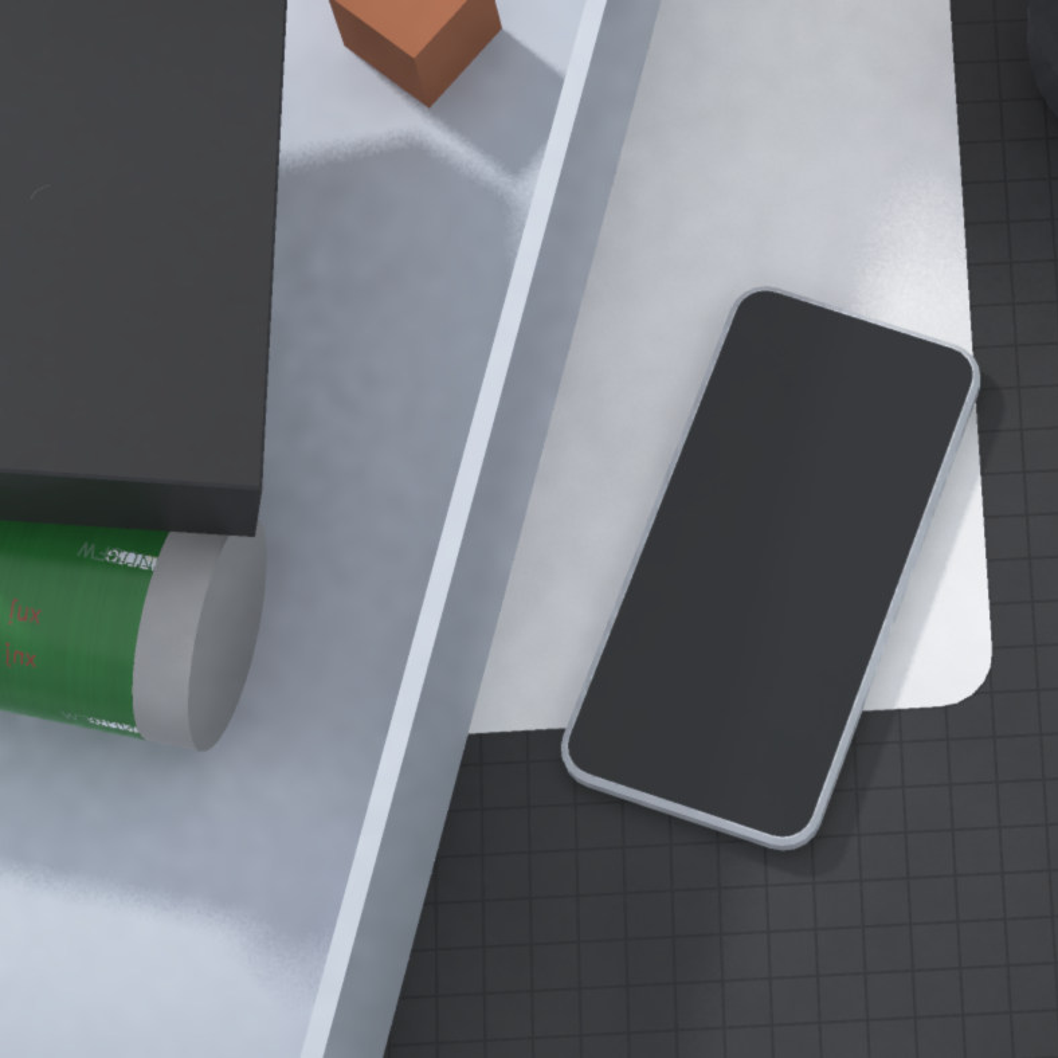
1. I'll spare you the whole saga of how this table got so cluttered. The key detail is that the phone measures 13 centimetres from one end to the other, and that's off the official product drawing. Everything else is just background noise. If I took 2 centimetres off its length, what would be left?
11 centimetres
